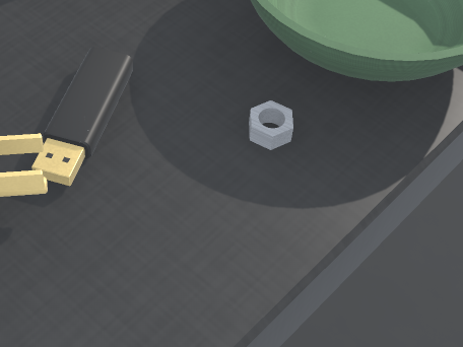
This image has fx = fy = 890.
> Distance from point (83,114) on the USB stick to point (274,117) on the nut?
Roughly 59 millimeters.
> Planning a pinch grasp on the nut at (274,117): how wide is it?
Around 13 millimeters, I'd say.
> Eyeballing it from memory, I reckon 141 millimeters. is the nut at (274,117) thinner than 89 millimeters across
Yes
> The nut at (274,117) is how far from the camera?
About 279 millimeters from the camera.
